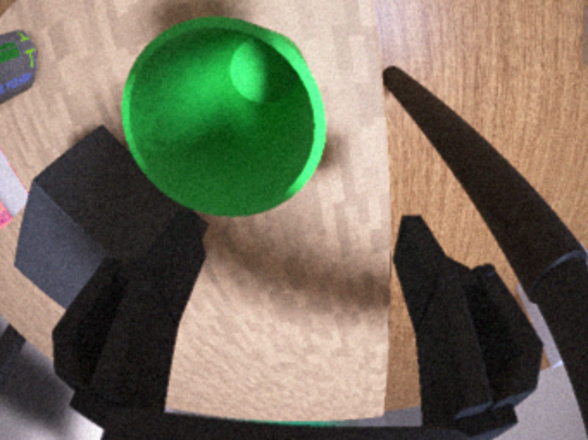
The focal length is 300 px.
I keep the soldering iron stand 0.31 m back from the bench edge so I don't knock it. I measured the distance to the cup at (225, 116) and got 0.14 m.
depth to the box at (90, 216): 0.15 m
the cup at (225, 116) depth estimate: 0.14 m
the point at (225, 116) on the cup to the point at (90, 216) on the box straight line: 0.1 m
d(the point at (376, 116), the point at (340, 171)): 0.04 m
